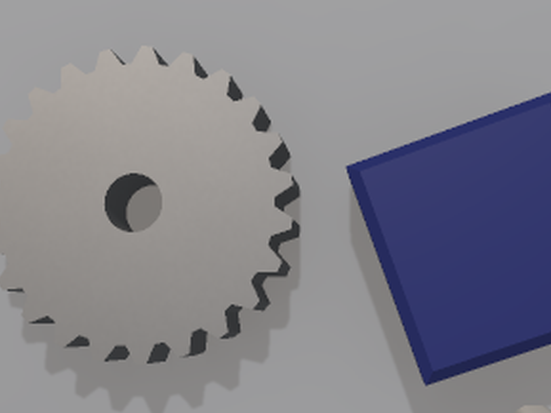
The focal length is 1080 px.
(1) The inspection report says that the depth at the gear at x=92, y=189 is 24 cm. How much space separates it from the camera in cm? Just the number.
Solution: 24
